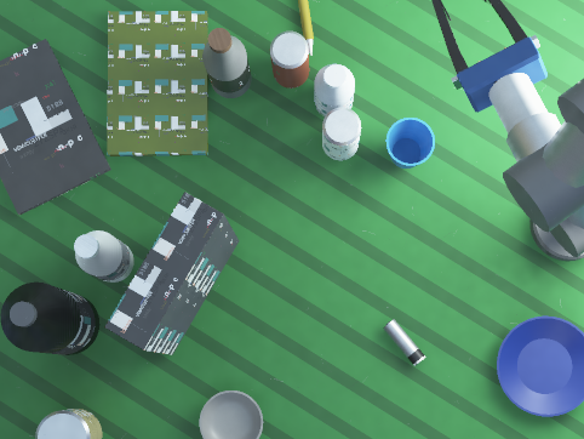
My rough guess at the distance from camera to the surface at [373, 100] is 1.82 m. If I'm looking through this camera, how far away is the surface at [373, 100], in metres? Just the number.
1.98
